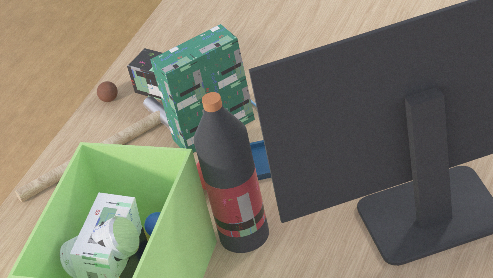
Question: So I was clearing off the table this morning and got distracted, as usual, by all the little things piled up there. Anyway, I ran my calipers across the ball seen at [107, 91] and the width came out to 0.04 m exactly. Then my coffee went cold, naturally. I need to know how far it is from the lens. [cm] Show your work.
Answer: Actual size = 4.0 cm (as stated)
Opposite edges: (96, 91), (117, 91)
Size in the image = 117 - 96 = 21 px
Focal length ≈ 1120 px
Depth = focal length * actual size / size in the image = 1120 * 4.0 / 21 = 213.3 cm
